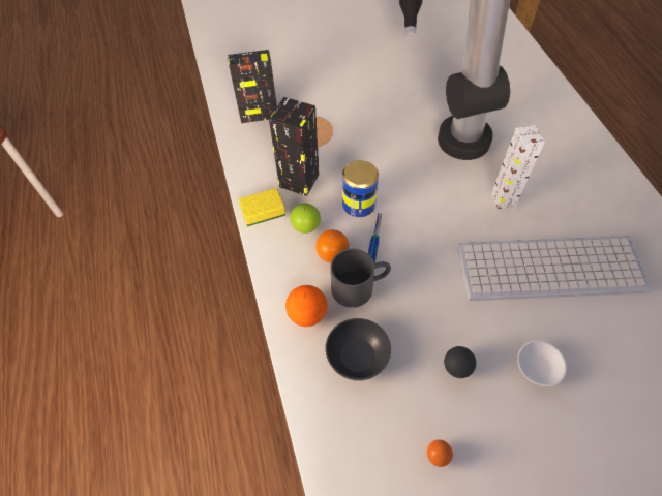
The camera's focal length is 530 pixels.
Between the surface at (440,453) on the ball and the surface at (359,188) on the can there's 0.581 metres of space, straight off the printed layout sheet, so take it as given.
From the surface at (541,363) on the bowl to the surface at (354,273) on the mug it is 0.44 metres.
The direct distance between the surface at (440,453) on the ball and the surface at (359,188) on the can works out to 0.581 metres.
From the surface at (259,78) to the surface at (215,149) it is 1.299 metres.
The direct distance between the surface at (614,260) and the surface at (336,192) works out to 0.67 metres.
